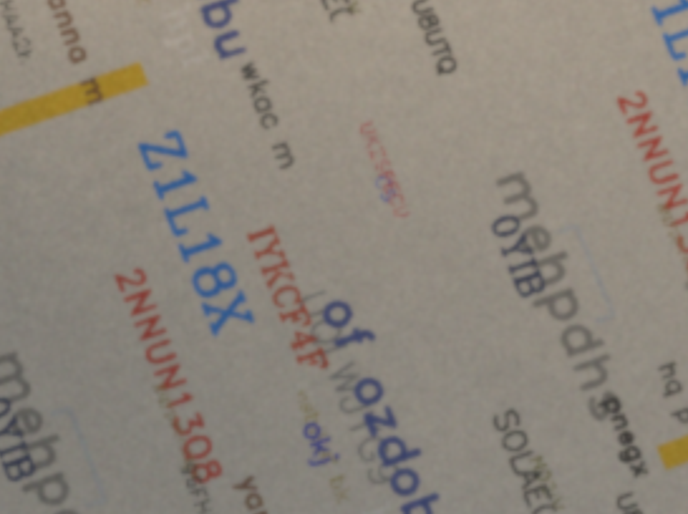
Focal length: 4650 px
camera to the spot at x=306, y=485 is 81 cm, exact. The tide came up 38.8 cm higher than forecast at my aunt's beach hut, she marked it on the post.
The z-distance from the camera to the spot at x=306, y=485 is 81 cm.
